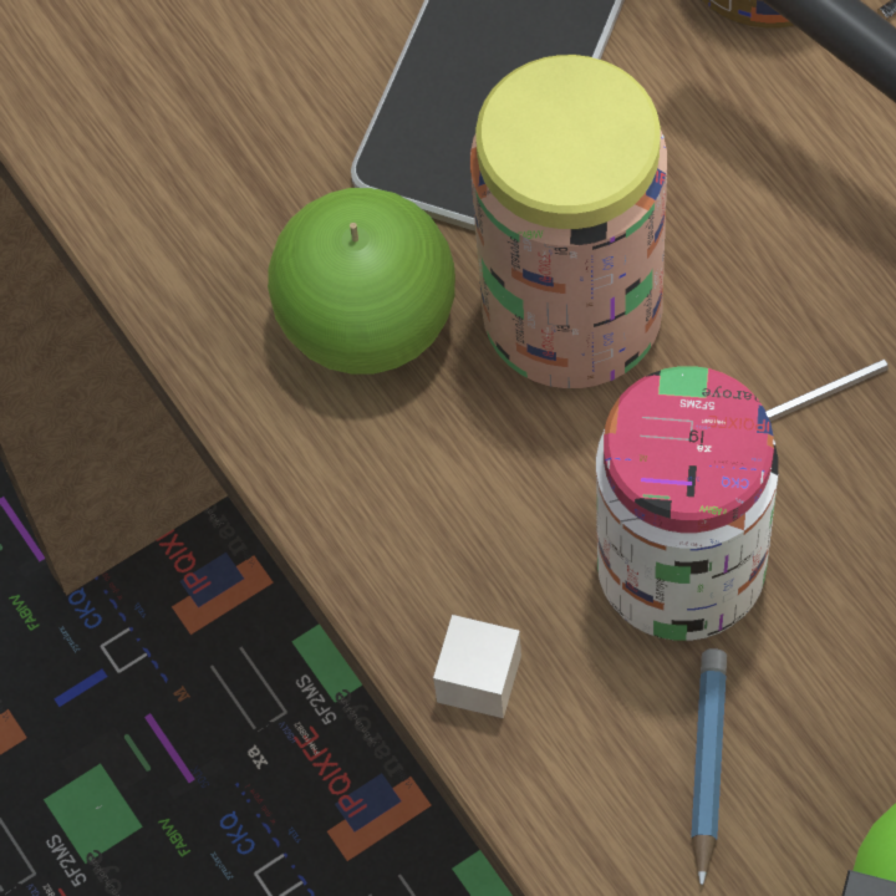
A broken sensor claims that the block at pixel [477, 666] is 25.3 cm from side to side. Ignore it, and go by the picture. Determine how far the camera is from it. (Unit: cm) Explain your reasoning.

True span ≈ 2.8 cm
Endpoints: (440, 656), (514, 675)
Span in the image = sqrt((514 - 440)^2 + (675 - 656)^2) = 76 px
Focal length ≈ 3000 px
Depth = focal length * true span / span in the image = 3000 * 2.8 / 76 = 110.5 cm
